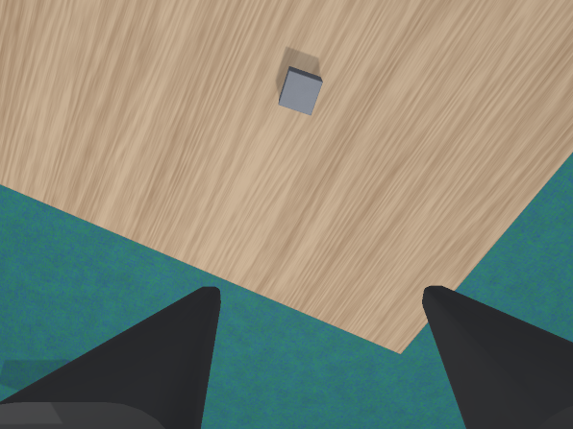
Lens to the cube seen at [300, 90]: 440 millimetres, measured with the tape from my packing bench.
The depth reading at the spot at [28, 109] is 486 millimetres.
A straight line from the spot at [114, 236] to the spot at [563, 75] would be 1711 millimetres long.
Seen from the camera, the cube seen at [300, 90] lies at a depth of 440 millimetres.
